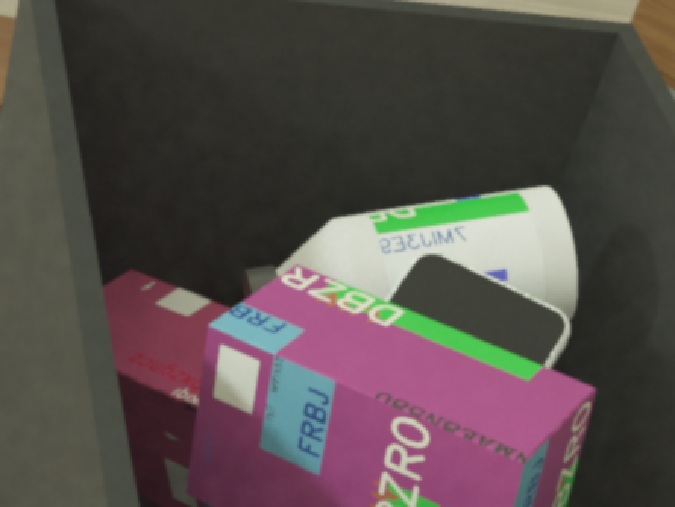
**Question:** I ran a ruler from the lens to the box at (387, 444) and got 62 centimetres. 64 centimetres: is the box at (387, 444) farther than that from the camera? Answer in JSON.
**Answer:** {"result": false}

